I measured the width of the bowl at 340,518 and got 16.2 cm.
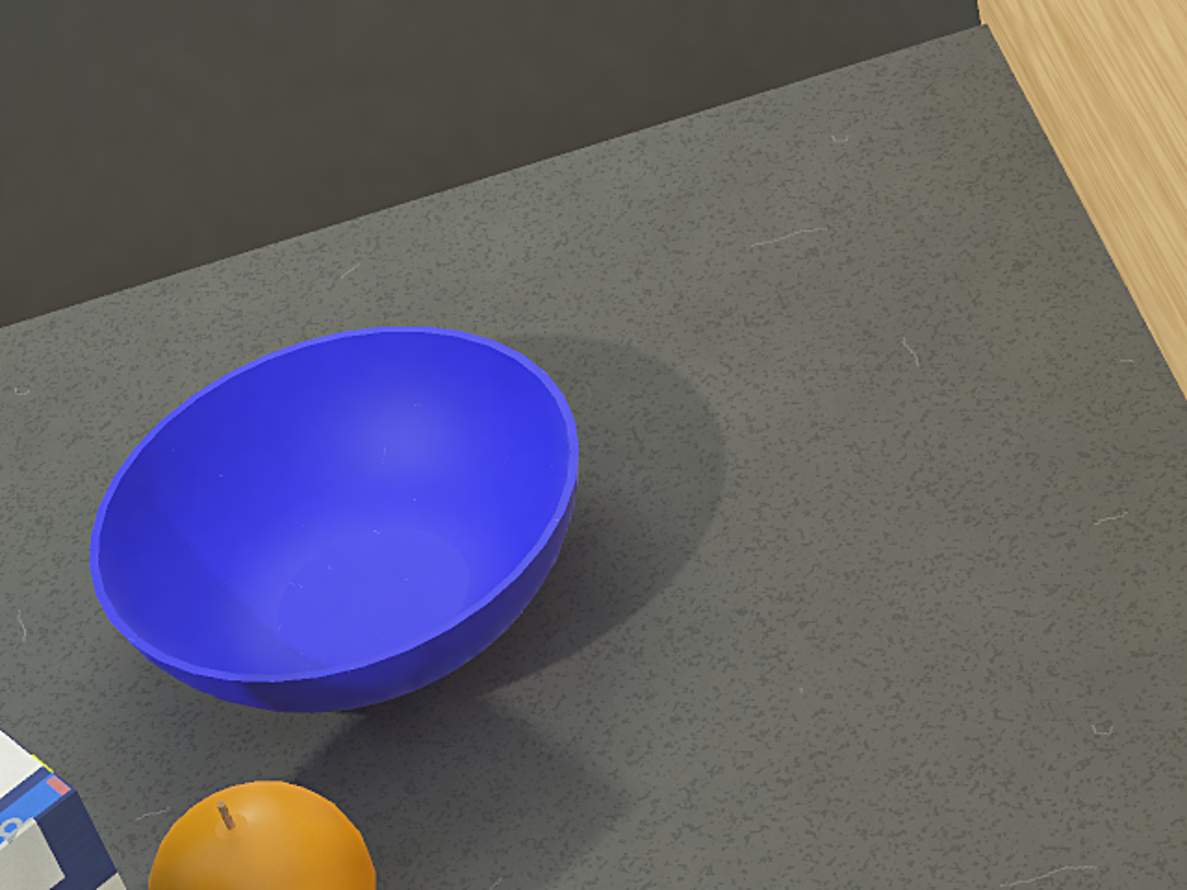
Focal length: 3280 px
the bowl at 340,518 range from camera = 113.6 cm
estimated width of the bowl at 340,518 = 16.2 cm
